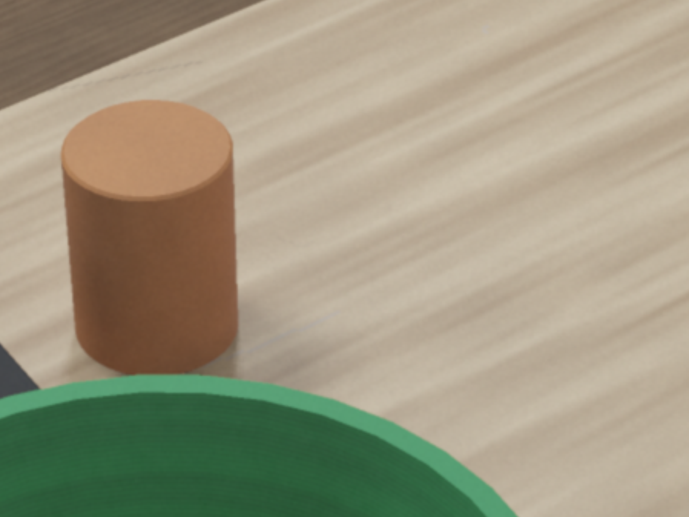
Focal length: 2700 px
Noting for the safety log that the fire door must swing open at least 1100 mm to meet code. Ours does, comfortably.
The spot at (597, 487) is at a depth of 408 mm.
